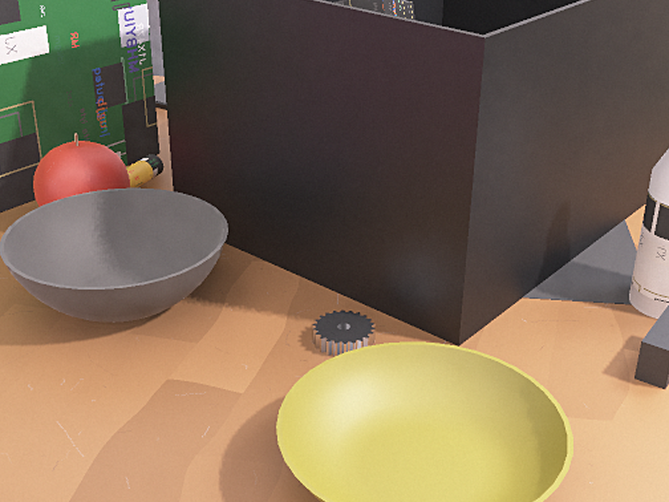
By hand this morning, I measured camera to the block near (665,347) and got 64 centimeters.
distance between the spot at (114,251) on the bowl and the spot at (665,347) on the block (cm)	45.5
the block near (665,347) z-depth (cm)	64
